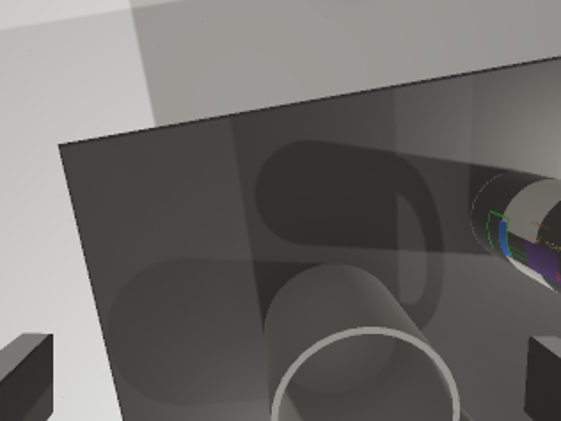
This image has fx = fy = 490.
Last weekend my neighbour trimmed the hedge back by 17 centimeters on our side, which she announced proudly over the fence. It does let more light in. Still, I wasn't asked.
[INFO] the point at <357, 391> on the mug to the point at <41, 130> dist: 84.3 centimeters
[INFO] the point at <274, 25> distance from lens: 91.3 centimeters
